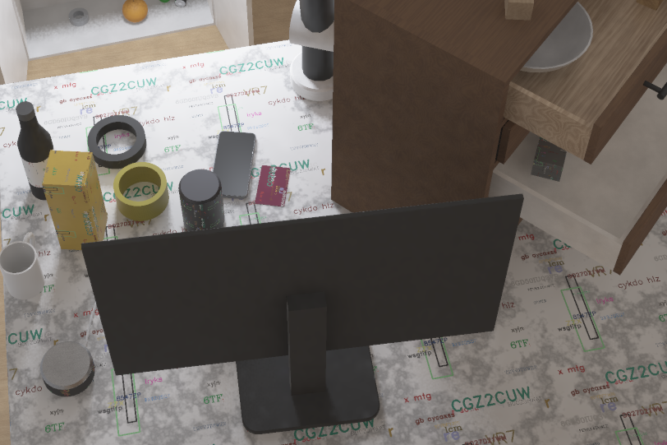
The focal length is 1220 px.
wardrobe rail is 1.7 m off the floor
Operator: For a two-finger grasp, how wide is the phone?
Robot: About 0.07 m across.
